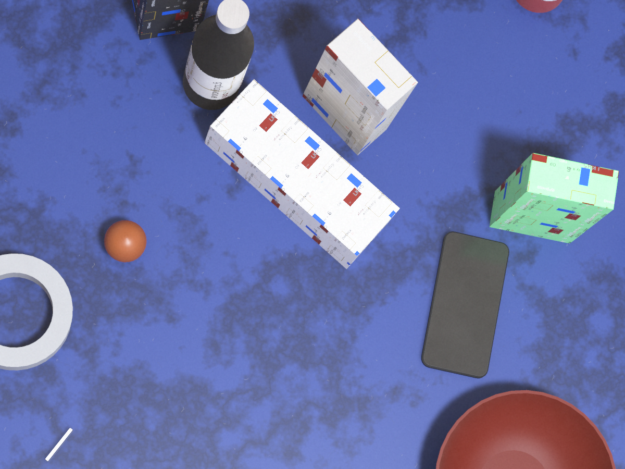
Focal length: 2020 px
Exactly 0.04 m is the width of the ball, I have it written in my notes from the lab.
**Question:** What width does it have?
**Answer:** 0.04 m

